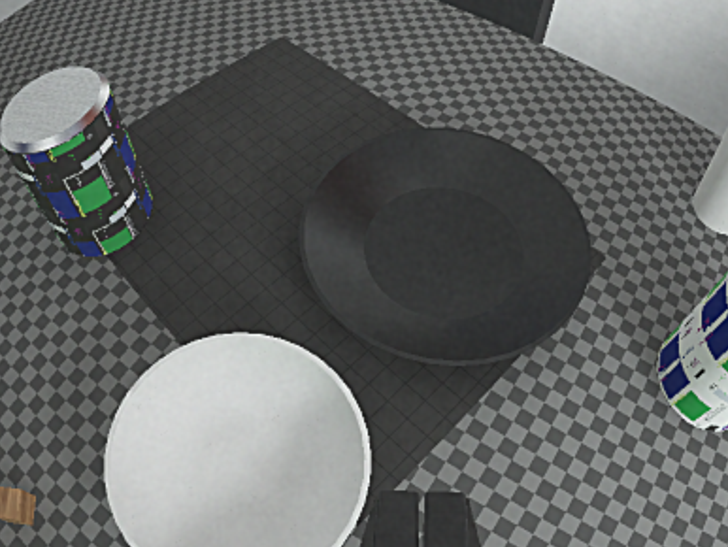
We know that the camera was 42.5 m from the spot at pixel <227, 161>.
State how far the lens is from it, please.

It looks closer to 42.5 cm, so I'd double-check that 42.5 m.

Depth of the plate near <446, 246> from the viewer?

roughly 37.8 cm

